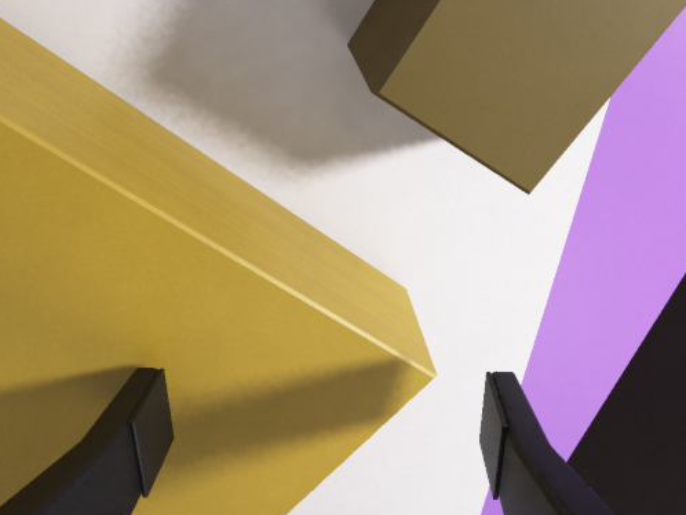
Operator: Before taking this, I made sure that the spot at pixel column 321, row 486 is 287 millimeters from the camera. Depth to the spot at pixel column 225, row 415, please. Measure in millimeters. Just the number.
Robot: 189
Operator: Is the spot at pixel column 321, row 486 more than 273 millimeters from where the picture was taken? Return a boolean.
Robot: True
